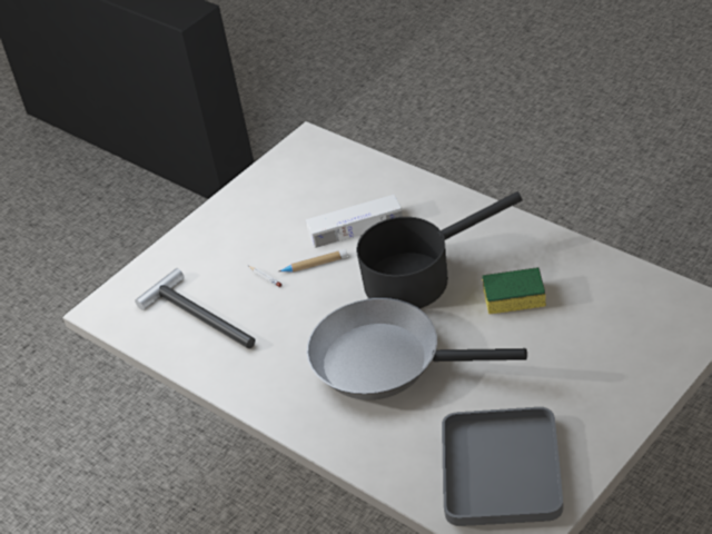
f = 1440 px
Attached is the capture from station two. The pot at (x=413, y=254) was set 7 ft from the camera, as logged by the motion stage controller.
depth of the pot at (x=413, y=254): 7 ft.
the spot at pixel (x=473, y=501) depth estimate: 6 ft.
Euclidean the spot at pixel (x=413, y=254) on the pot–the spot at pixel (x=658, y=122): 4 ft.
